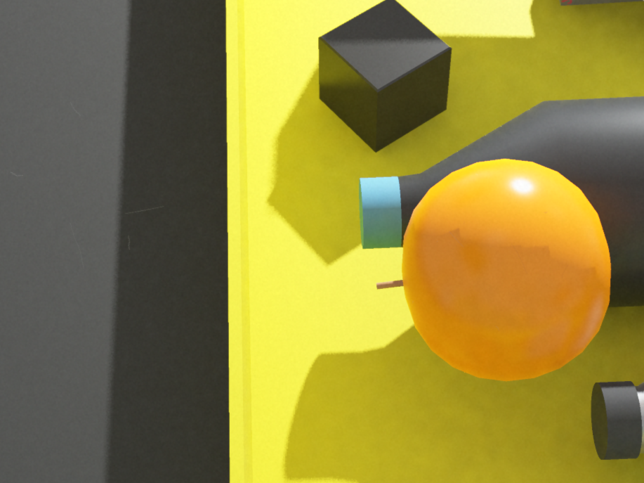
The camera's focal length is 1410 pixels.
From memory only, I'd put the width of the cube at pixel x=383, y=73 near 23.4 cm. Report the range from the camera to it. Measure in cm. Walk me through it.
True span ≈ 6.5 cm
Edge pixels: (328, 106), (440, 38)
Span in pixels = √((440 - 328)² + (106 - 38)²) = 131 px
Depth = focal length × true span / span in pixels = 1410 × 6.5 / 131 = 70.0 cm
